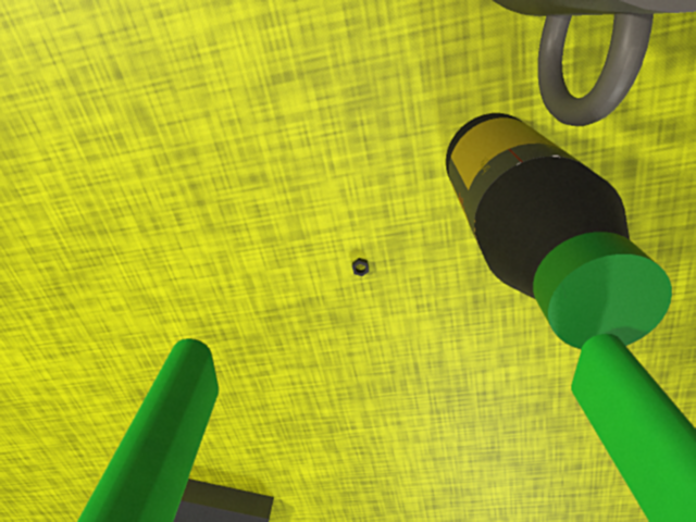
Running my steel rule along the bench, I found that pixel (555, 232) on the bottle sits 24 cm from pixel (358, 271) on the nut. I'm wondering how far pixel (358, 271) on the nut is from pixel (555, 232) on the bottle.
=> The segment joining pixel (555, 232) on the bottle and pixel (358, 271) on the nut has a length of 24 cm.
